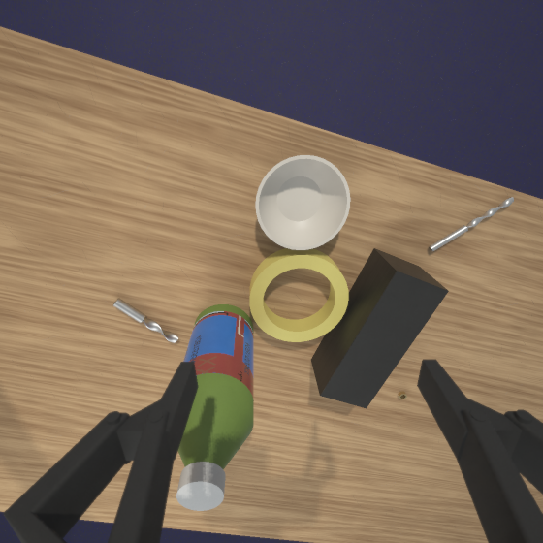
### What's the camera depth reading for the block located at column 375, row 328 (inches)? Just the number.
12.2

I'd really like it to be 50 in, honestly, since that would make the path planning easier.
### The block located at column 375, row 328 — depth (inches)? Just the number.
12.2

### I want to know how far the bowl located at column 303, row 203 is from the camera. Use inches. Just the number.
12.3

